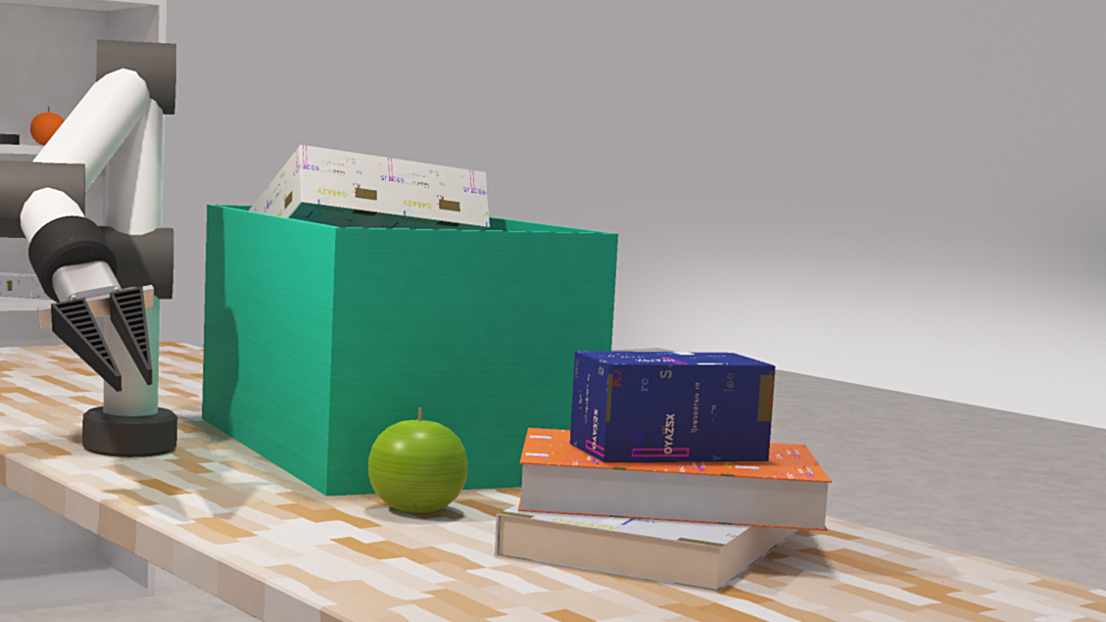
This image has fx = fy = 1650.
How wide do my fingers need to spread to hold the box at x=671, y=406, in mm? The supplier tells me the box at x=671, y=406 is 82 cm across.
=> I think there's been a mix-up: it looks like 82 mm, not 82 cm.
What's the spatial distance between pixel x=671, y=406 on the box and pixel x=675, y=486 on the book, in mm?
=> ~62 mm.
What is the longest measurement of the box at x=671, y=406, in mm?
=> ~147 mm.
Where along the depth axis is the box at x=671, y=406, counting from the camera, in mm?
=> ~1197 mm.
